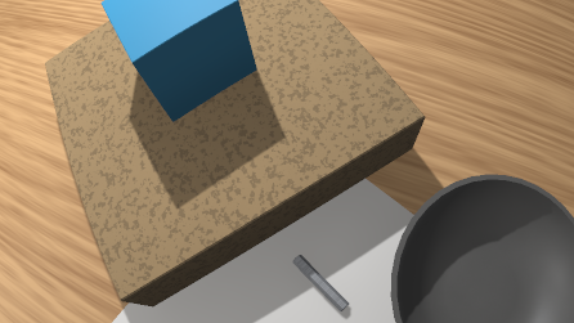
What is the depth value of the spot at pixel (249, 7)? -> Approximately 0.251 m
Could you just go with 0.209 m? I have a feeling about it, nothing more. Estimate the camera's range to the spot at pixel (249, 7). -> Approximately 0.251 m
